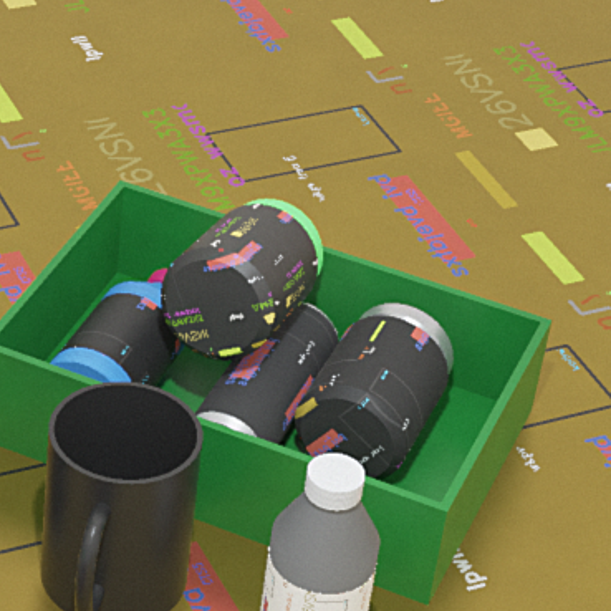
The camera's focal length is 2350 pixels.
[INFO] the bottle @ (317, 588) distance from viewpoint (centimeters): 125
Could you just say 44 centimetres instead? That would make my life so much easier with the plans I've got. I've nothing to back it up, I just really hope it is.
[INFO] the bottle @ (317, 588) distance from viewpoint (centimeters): 125
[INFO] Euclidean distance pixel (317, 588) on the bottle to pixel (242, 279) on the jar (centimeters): 23
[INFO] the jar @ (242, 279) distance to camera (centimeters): 140
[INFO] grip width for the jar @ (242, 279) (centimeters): 7
